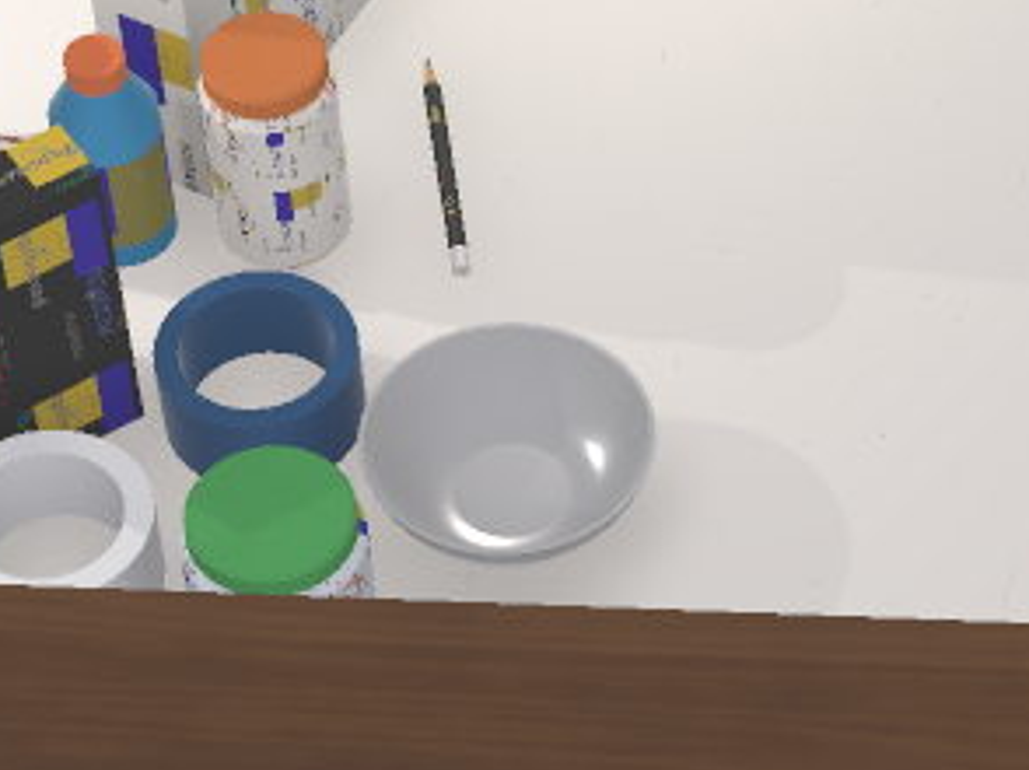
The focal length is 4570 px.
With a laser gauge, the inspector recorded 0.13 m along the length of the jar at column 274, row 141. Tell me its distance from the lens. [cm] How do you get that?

True size = 13.0 cm (given)
Opposite edges: (256, 12), (293, 268)
Size in the image = √((293 − 256)² + (268 − 12)²) = 259 px
Distance from the camera = focal length × true size / size in the image = 4570 × 13.0 / 259 = 229.4 cm
